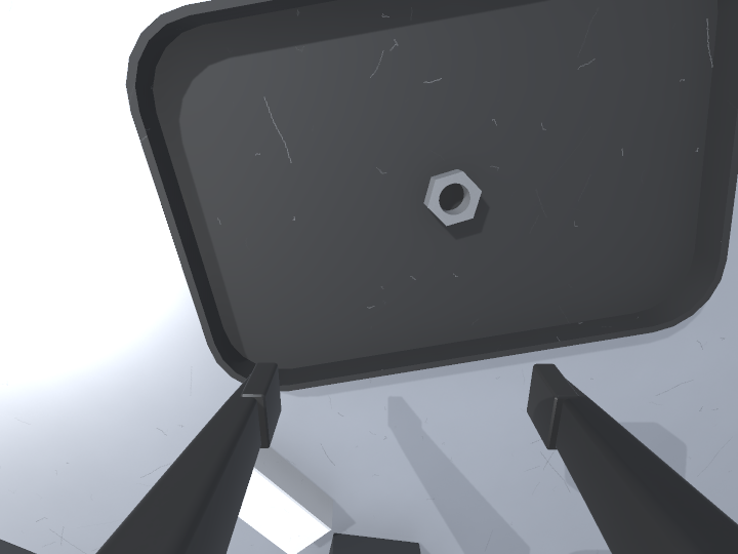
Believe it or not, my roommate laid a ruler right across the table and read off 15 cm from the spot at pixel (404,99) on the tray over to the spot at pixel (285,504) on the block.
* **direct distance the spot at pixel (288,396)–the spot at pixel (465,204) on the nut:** 9.7 cm
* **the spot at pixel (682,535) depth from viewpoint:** 5.4 cm
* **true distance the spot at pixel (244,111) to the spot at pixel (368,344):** 8.7 cm
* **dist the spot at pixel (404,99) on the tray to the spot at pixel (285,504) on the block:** 15 cm
